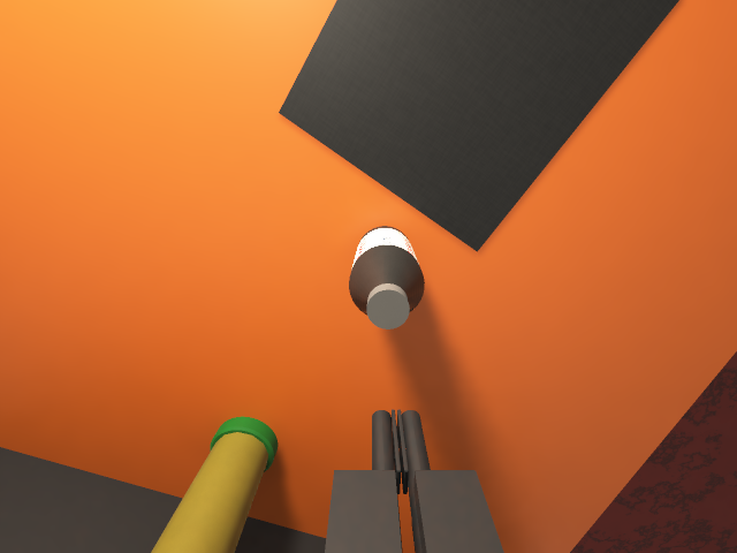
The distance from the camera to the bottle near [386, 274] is 0.246 m.
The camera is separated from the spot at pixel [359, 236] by 0.376 m.
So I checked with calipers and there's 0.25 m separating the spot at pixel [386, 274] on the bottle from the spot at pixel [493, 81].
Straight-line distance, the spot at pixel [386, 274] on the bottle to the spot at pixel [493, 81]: 0.25 m.
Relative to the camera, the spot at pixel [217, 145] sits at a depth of 0.376 m.
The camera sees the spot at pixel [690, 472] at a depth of 1.554 m.
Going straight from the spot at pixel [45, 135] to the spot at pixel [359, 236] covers 0.382 m.
